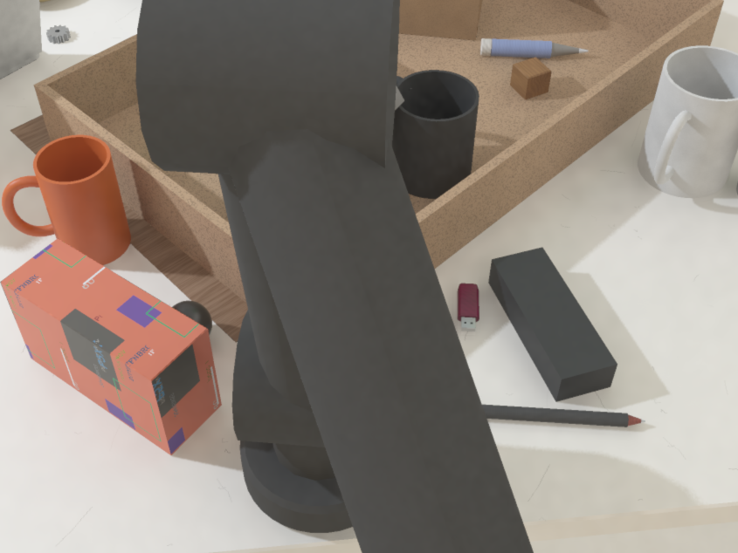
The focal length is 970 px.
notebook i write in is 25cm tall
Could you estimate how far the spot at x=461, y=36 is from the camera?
111.1cm

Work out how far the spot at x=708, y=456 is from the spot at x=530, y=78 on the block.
45cm

